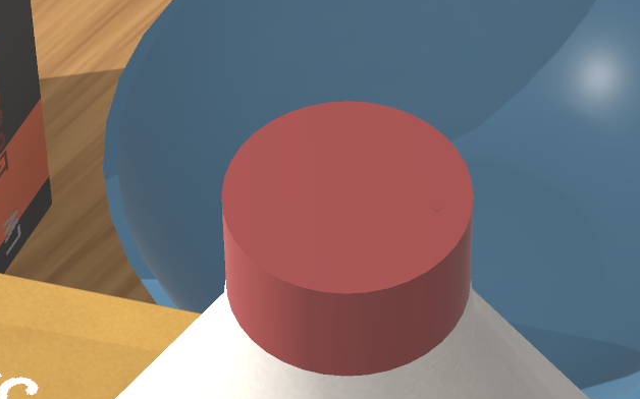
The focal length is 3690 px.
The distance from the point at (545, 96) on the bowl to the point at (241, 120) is 2.8 inches.
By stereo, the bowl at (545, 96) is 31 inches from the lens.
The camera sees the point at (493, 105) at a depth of 31.1 inches.
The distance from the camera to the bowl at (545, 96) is 31 inches.
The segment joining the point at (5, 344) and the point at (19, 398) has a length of 0.5 inches.
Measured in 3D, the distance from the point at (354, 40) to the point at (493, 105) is 1.3 inches.
